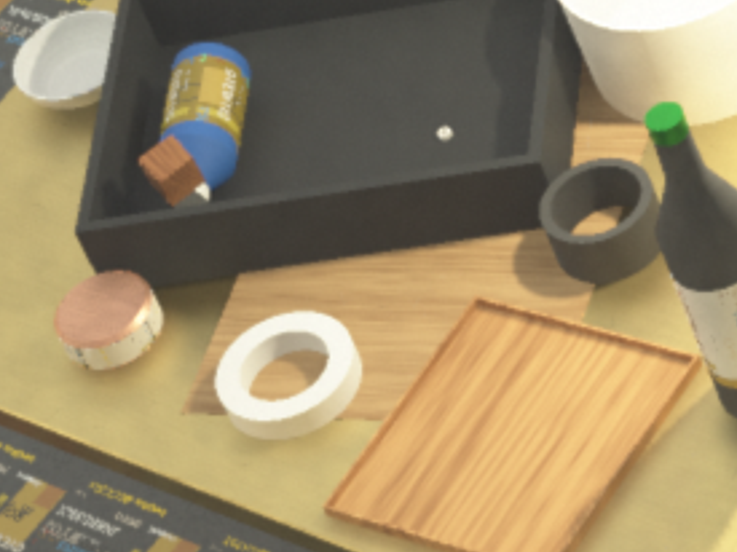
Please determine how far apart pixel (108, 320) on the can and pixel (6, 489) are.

around 0.87 metres

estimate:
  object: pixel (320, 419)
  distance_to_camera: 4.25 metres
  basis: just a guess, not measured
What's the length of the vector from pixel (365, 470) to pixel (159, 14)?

around 0.58 metres

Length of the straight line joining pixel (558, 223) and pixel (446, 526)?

around 0.3 metres

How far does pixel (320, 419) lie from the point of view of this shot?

around 4.02 metres

